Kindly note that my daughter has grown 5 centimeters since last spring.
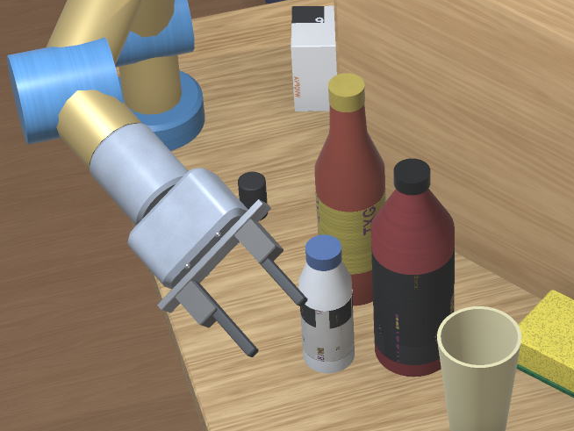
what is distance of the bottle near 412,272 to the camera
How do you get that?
True span ≈ 6.8 cm
Opposite edges: (372, 267), (454, 267)
Span in pixels = 454 − 372 = 82 px
Focal length ≈ 2310 px
Distance from the camera = focal length × true span ÷ span in pixels = 2310 × 6.8 ÷ 82 = 191.6 cm
